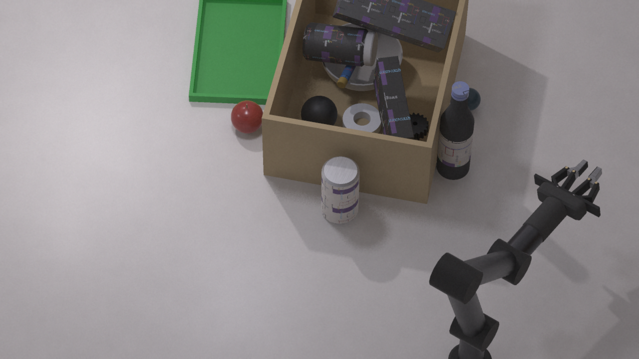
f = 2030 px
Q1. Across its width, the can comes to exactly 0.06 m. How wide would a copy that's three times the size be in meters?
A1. 0.18 m

